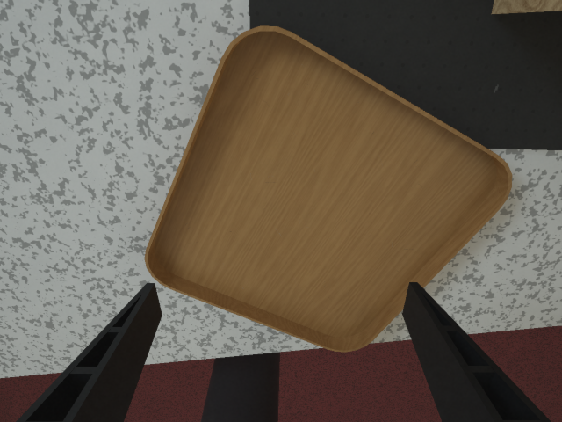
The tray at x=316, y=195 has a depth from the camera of 21.9 cm.
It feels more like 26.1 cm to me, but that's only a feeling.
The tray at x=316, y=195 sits 21.9 cm from the camera.
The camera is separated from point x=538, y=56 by 18 cm.
